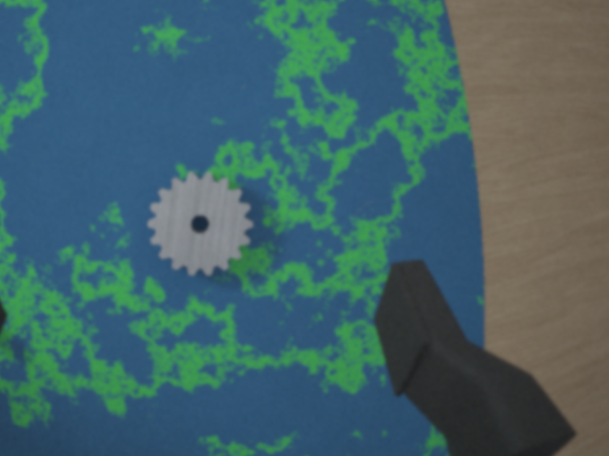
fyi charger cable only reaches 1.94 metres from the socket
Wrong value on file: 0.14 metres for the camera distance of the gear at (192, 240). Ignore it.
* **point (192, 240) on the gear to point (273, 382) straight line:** 0.08 metres
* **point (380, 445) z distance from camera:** 0.22 metres
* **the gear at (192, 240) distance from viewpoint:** 0.18 metres
